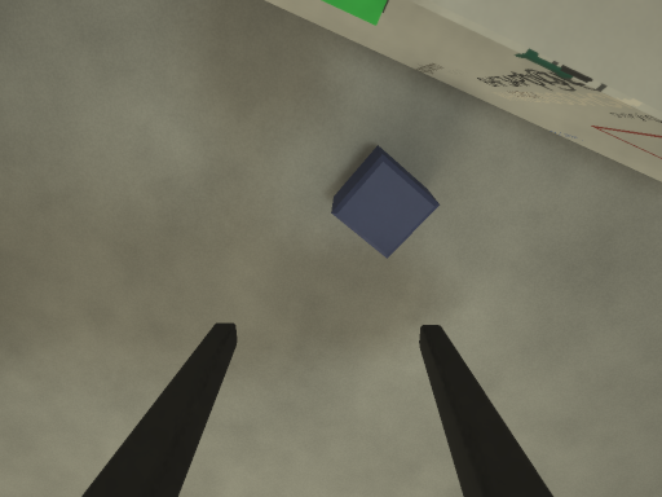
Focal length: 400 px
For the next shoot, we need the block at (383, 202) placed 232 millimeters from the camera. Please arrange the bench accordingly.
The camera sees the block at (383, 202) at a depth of 122 millimeters.
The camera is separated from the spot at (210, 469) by 199 millimeters.
